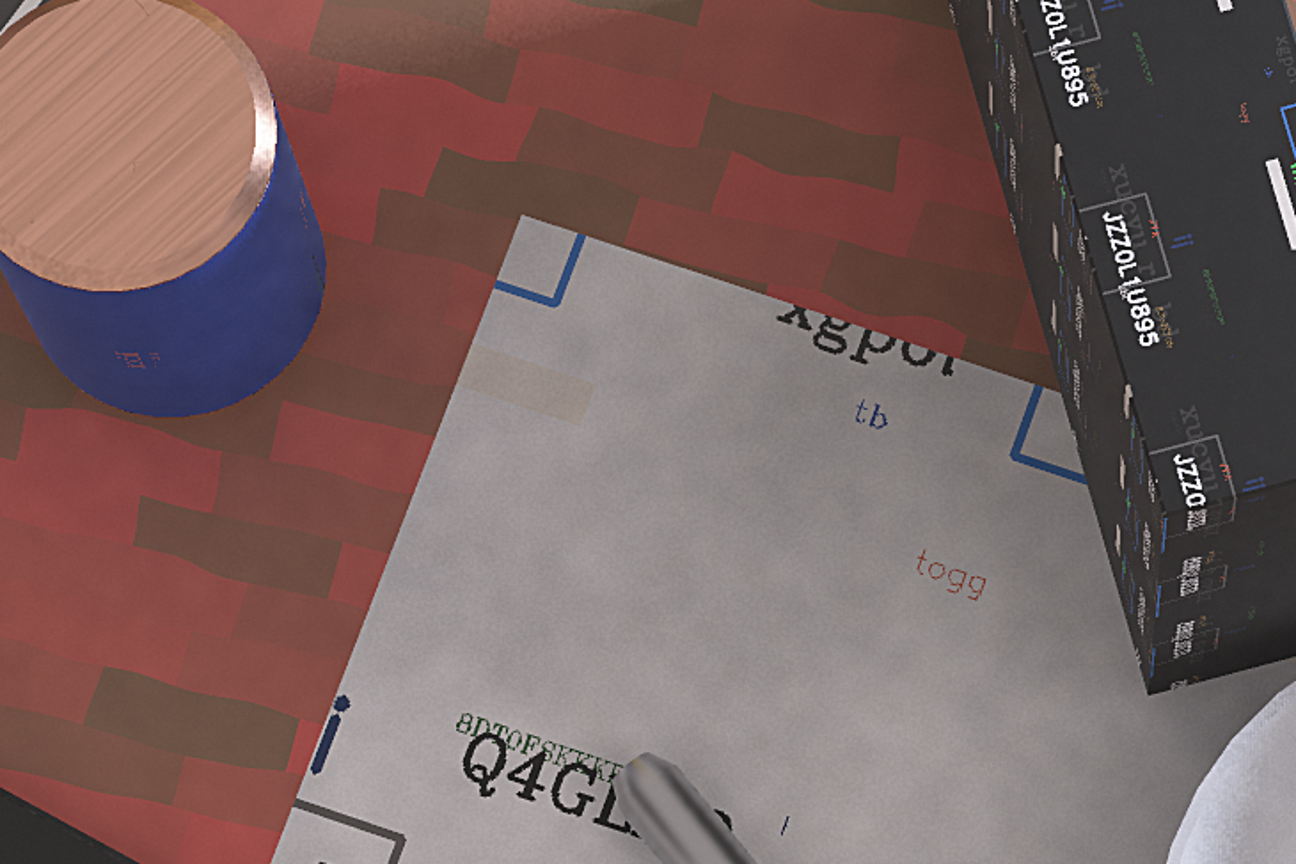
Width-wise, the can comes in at 0.07 meters.
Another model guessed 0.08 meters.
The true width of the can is 0.07 meters.
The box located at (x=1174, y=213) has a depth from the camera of 1.3 meters.
